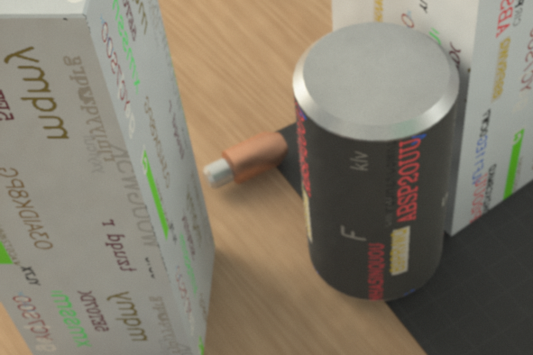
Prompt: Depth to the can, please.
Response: I'd say 0.353 metres.

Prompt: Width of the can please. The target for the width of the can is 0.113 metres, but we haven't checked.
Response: Looks like 0.062 metres.

